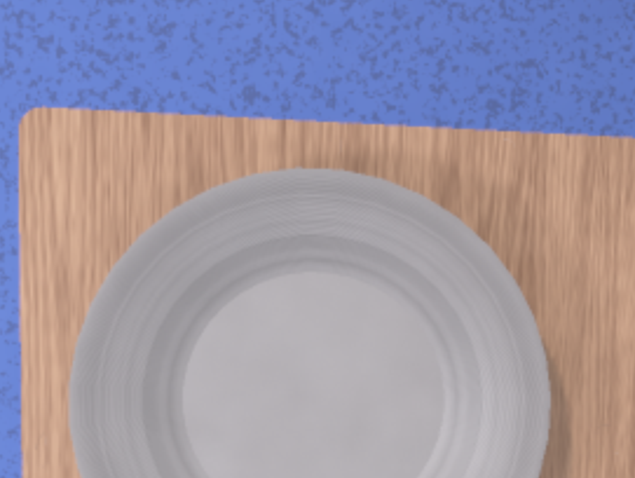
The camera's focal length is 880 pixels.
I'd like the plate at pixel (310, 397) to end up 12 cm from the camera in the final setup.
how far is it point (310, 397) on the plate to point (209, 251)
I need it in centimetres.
8.1 cm
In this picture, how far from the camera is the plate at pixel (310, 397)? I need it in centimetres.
40.2 cm
